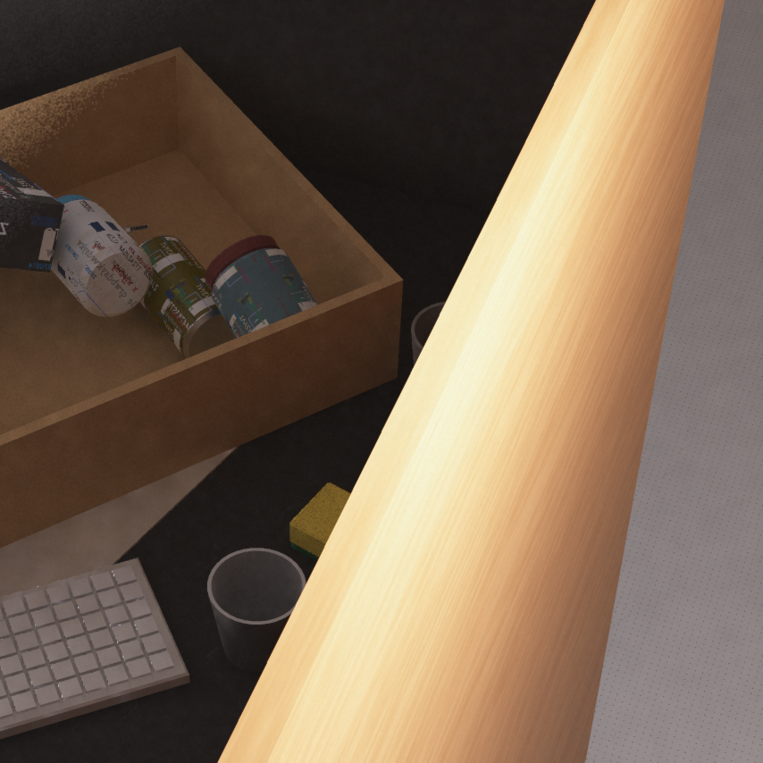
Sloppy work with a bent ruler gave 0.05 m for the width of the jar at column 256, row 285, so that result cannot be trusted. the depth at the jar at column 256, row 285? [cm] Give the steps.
Actual size ≈ 7.7 cm
Opposite edges: (218, 308), (293, 263)
Size in pixels = √((293 - 218)² + (308 - 263)²) = 87 px
Focal length ≈ 2110 px
Depth = focal length · actual size / size in pixels = 2110 · 7.7 / 87 = 186.7 cm
